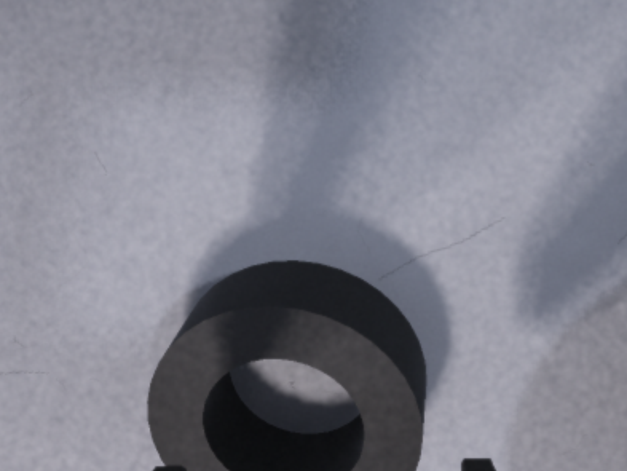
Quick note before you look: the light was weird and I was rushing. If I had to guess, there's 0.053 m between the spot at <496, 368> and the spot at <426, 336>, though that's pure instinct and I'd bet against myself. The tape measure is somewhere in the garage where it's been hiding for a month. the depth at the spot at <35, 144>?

roughly 0.158 m

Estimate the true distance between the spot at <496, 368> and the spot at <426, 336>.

roughly 0.016 m

